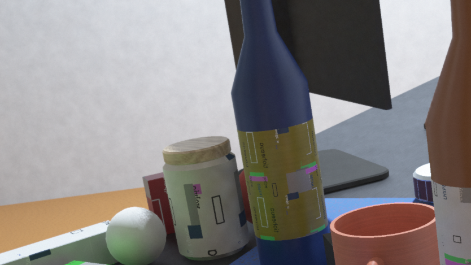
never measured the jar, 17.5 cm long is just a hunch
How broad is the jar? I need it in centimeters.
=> 7.9
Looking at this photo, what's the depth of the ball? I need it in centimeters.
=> 90.7
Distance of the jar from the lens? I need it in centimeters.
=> 90.3
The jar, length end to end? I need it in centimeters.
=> 13.5
